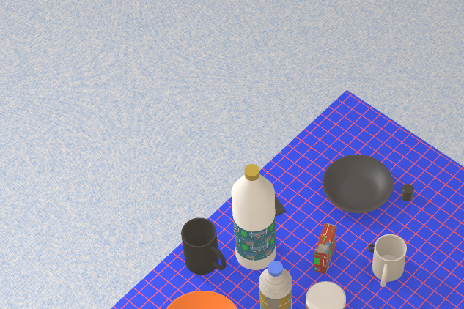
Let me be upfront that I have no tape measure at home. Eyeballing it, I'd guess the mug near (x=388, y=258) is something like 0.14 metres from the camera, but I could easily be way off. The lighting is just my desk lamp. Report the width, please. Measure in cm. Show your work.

Depth: about 258.9 cm
Edge pixels: (373, 259), (404, 262)
Span in pixels = sqrt((404 - 373)^2 + (262 - 259)^2) = 31 px
Focal length: about 1230 px
Physical span = depth * span in pixels / focal length = 258.9 * 31 / 1230 = 6.5 cm
